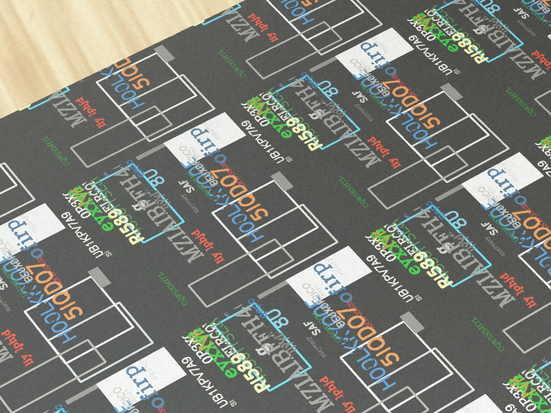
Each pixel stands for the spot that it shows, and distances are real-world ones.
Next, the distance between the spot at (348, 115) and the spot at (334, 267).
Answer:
5 centimetres
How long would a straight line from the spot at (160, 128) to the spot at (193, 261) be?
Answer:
5 centimetres
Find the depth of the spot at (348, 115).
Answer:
58 centimetres
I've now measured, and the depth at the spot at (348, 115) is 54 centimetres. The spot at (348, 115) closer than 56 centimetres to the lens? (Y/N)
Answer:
Y
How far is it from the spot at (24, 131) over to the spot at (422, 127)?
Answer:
10 centimetres
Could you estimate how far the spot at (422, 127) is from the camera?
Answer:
54 centimetres
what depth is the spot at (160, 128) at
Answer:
54 centimetres
